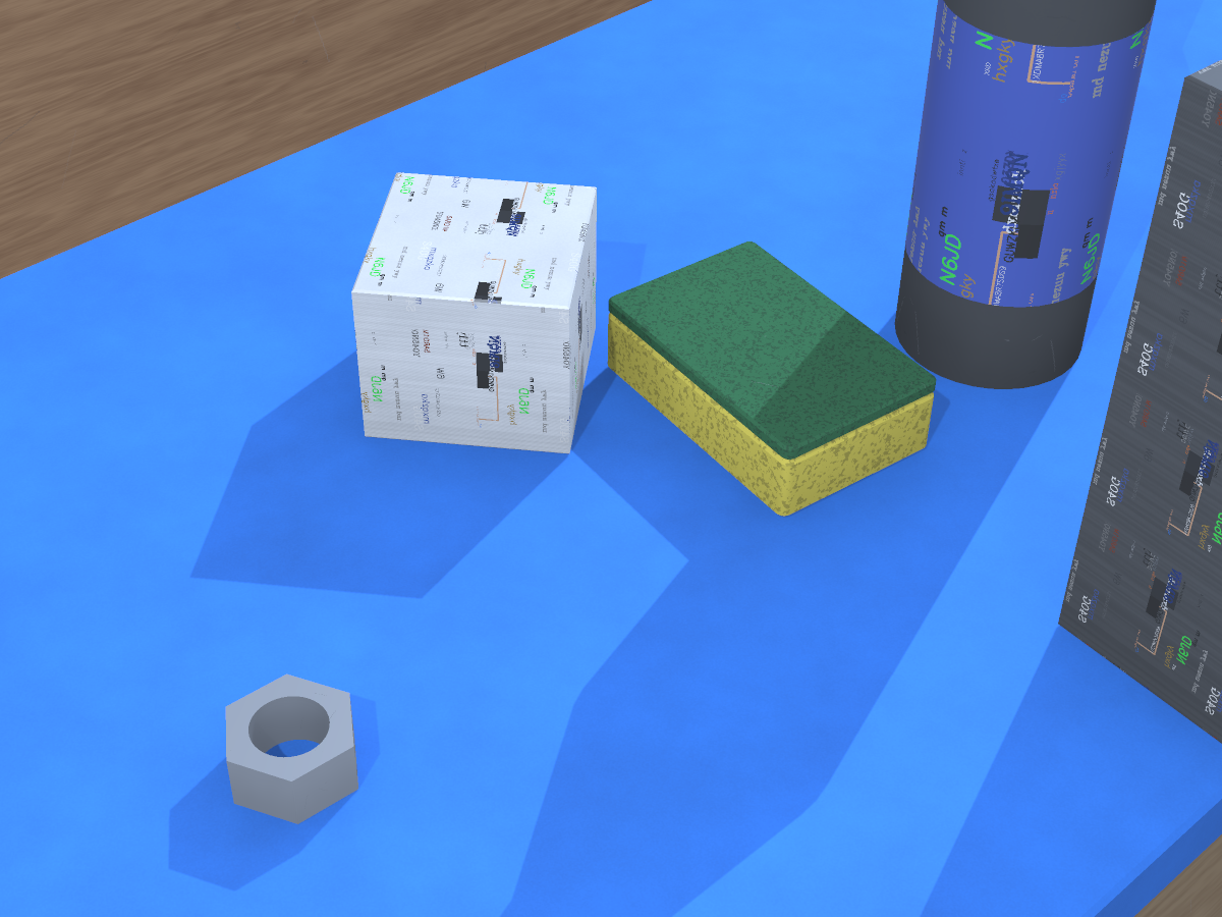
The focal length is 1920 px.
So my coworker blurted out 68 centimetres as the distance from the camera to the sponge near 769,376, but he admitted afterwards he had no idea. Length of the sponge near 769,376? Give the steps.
Depth ≈ 73.1 cm
Endpoints: (662, 276), (882, 468)
Size in pixels = √((882 − 662)² + (468 − 276)²) = 292 px
Physical size = depth × size in pixels / focal length = 73.1 × 292 / 1920 = 11.1 cm
